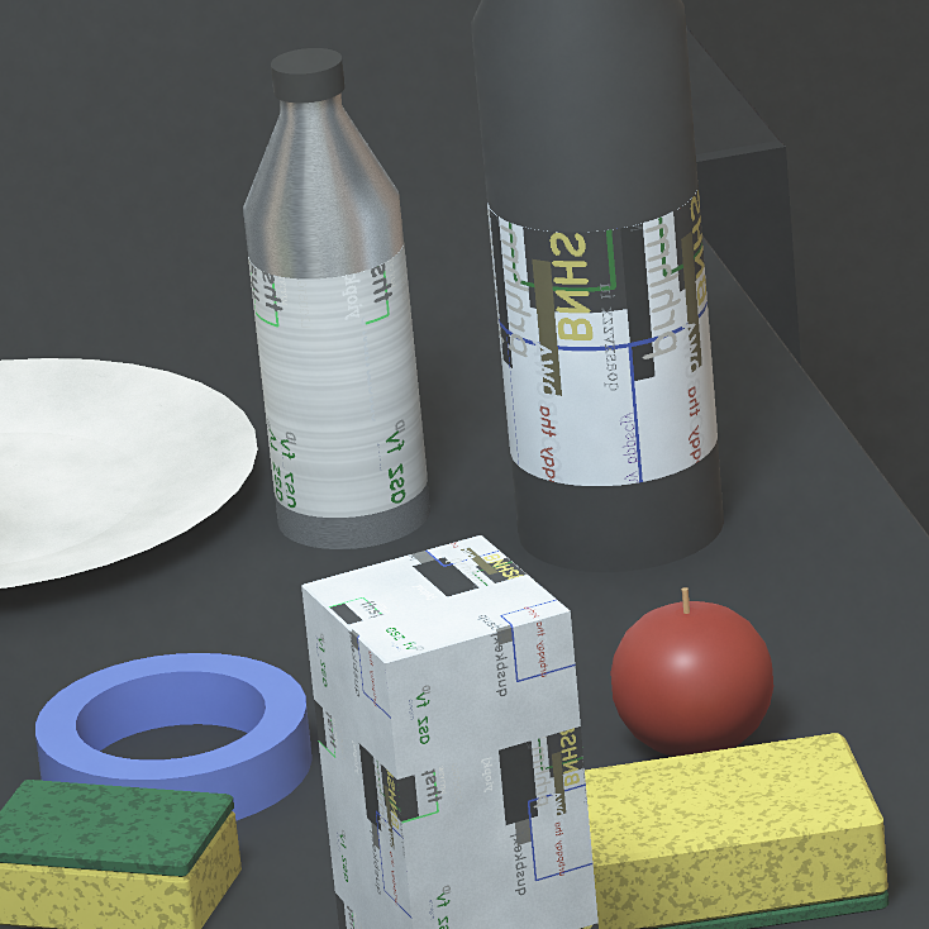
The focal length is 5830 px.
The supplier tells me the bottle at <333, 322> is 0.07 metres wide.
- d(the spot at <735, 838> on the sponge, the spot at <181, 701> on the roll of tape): 0.32 metres.
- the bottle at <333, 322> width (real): 0.07 metres.
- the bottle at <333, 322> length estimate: 0.23 metres.
